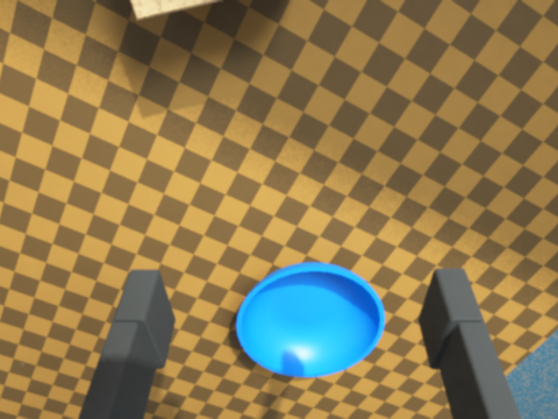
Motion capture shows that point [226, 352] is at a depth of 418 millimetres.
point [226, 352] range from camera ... 418 millimetres.
